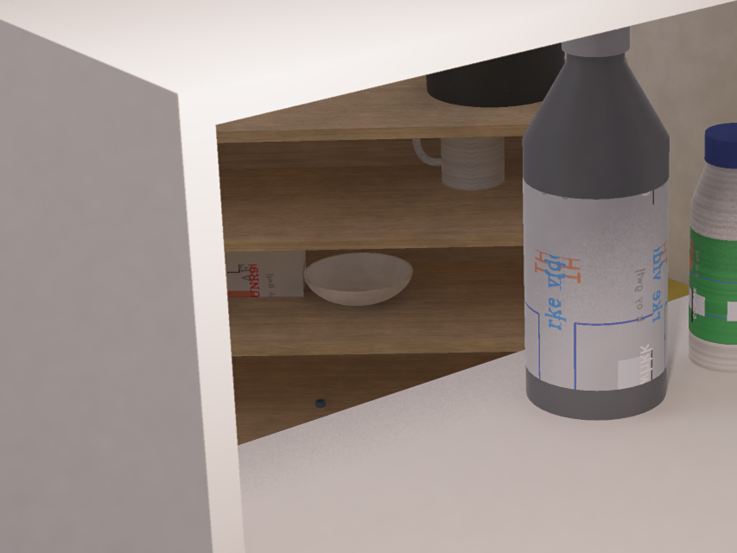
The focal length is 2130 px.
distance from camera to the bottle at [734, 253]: 0.992 metres
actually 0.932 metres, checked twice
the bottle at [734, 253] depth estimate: 0.932 metres
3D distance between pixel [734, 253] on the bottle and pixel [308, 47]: 0.41 metres
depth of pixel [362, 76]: 0.561 metres
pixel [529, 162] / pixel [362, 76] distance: 0.338 metres
